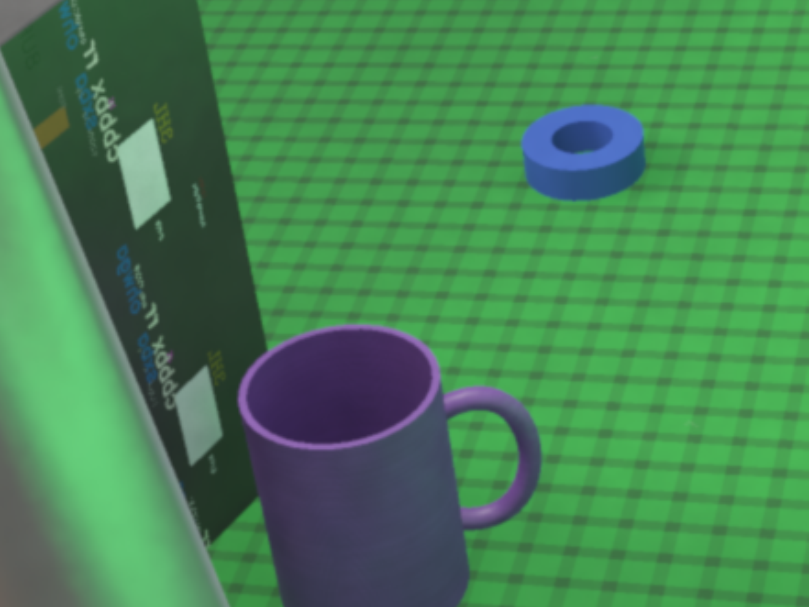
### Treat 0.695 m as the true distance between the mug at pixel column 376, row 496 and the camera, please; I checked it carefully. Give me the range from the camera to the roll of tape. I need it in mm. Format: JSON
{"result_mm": 891}

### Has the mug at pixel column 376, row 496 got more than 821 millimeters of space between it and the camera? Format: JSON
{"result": false}

